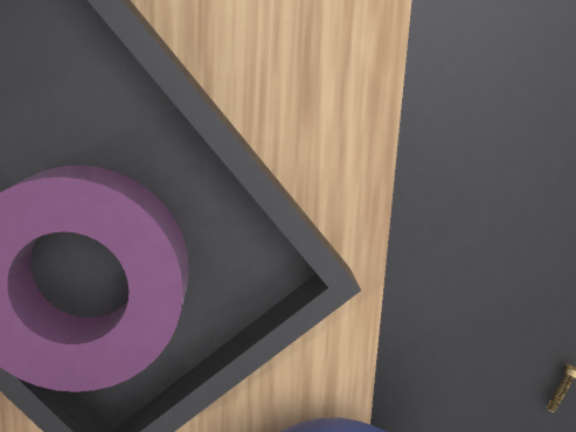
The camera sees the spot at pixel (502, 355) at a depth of 21 cm.
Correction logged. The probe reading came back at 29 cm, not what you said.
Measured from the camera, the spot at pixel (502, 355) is 29 cm away.
